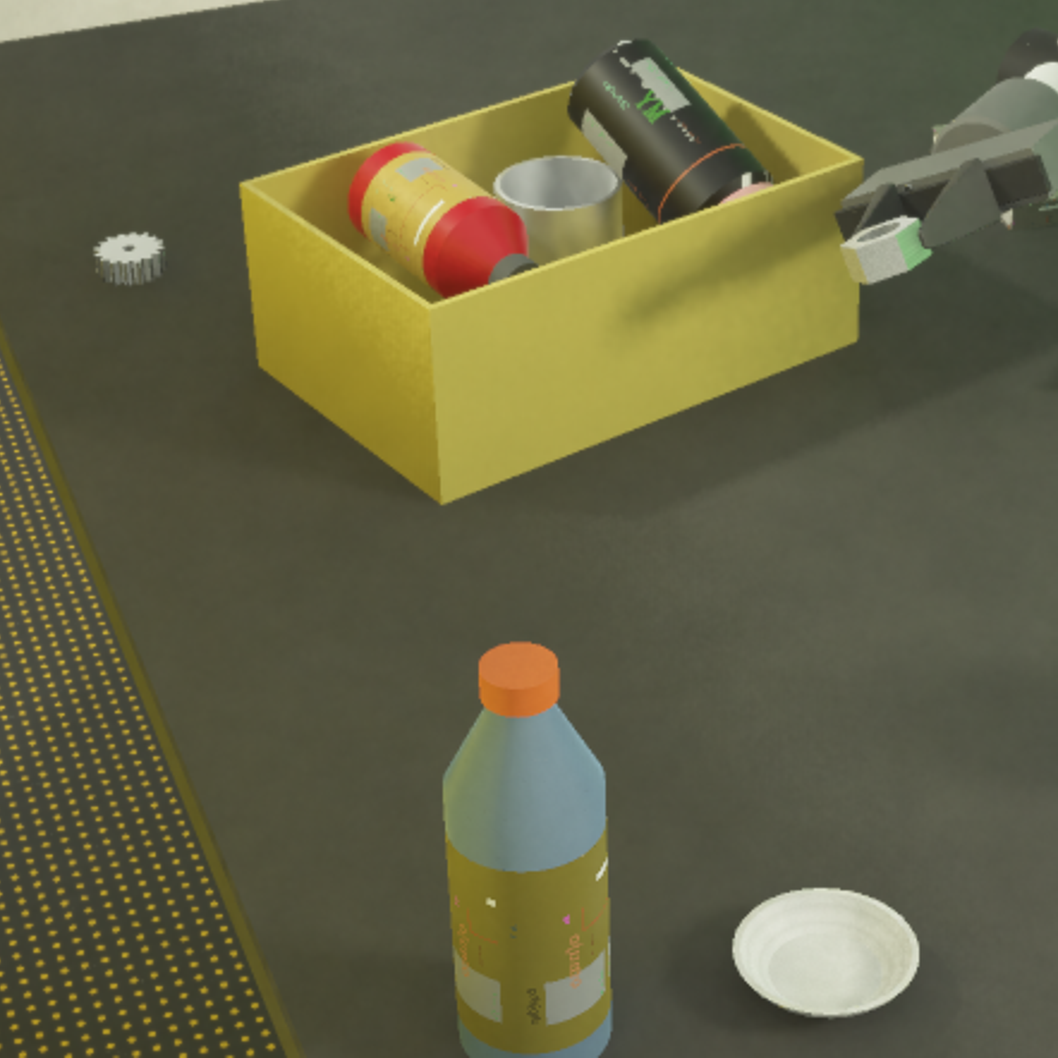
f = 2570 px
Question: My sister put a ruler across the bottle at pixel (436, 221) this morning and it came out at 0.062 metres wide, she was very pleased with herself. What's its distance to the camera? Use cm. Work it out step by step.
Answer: Physical size = 6.2 cm (as stated)
Endpoints: (409, 272), (473, 185)
Size in pixels = √((473 − 409)² + (272 − 185)²) = 108 px
Depth = focal length × physical size ÷ size in pixels = 2570 × 6.2 ÷ 108 = 147.5 cm
